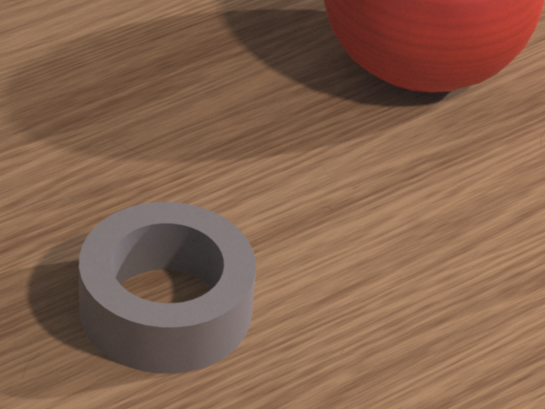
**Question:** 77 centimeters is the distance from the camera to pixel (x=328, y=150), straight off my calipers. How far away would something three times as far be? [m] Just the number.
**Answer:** 2.31

